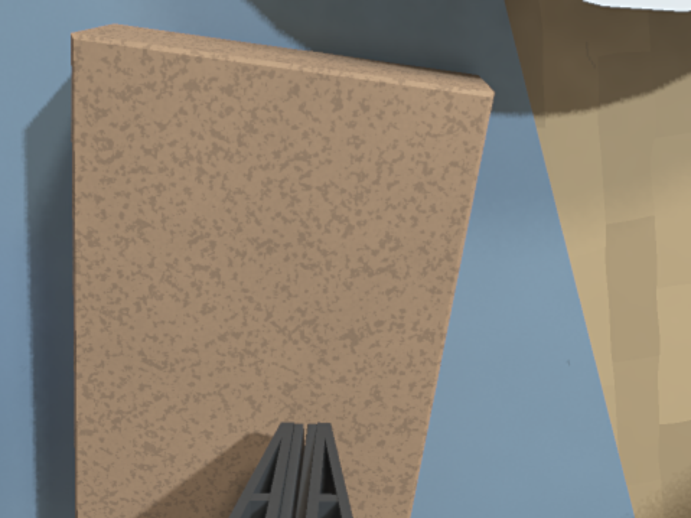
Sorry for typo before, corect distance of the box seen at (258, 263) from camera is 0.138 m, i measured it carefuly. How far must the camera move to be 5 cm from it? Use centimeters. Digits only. 8.8
